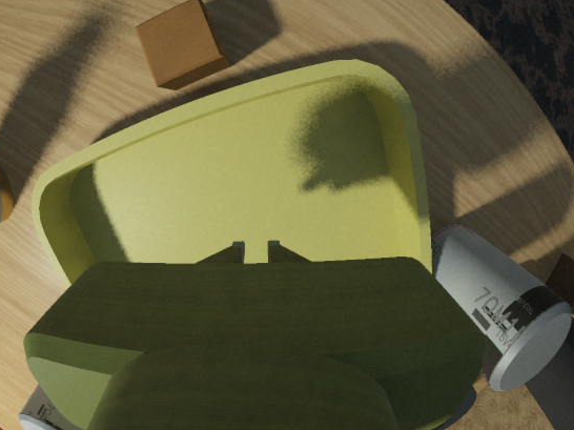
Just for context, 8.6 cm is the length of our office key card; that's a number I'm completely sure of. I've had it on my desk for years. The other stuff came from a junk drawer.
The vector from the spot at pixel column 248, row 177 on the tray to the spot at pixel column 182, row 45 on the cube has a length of 9.1 cm.
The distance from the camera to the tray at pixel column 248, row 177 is 18.6 cm.
